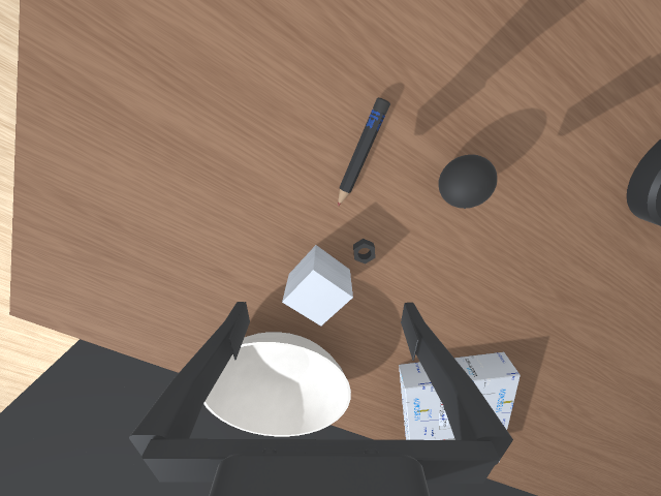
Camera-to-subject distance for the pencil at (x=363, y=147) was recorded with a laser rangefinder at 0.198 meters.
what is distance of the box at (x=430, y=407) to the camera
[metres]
Approximately 0.318 meters
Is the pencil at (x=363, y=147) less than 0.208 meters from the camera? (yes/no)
Yes
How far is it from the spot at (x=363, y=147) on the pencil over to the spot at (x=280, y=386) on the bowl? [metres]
Approximately 0.306 meters
